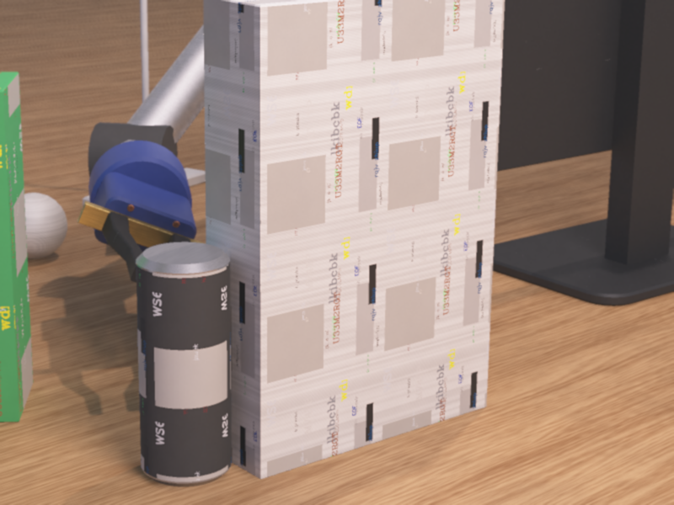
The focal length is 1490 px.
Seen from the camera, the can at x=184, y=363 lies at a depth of 83.6 cm.
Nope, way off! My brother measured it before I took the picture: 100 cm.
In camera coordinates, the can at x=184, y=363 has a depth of 100 cm.
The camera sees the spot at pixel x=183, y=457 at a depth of 101.9 cm.
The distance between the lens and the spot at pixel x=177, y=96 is 145 cm.
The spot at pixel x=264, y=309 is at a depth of 100.9 cm.
